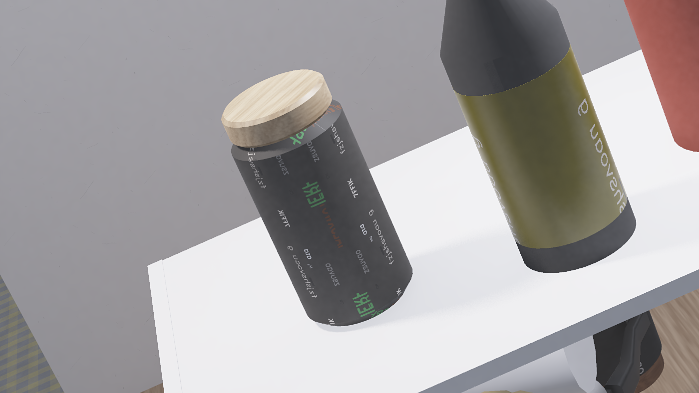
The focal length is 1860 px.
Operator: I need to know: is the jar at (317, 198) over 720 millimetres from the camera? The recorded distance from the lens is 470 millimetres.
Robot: No
